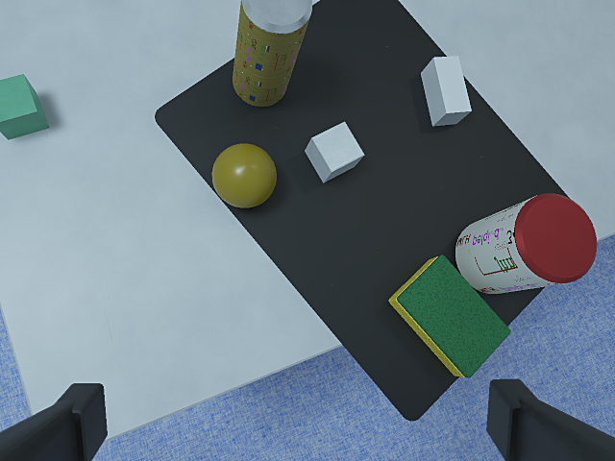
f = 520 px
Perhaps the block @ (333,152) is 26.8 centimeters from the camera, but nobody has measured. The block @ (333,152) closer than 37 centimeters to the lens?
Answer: no
